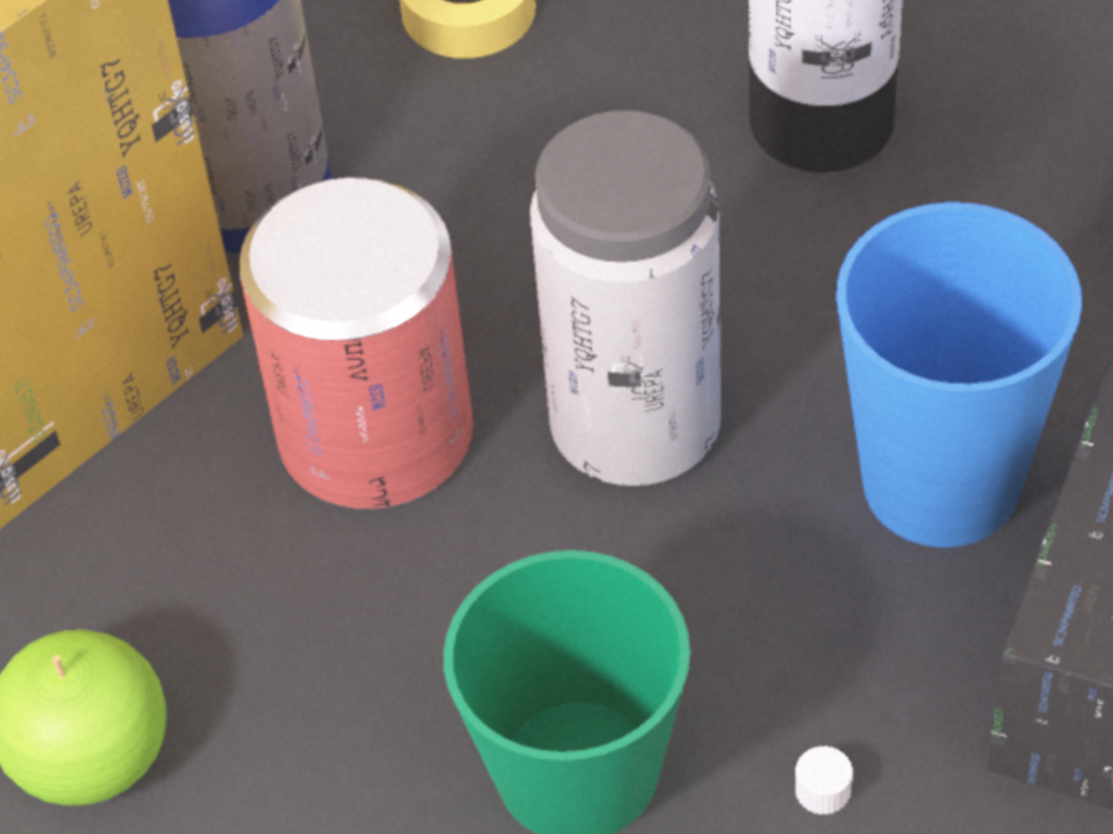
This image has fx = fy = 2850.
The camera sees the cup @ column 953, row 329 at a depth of 104 centimeters.
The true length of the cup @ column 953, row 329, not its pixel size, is 12 centimeters.
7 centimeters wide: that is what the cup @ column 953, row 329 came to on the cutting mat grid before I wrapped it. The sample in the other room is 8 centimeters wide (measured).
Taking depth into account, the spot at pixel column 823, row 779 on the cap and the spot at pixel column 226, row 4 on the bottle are 33 centimeters apart.
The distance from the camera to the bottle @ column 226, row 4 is 96 centimeters.
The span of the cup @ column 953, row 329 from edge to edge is 7 centimeters.
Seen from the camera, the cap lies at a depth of 90 centimeters.
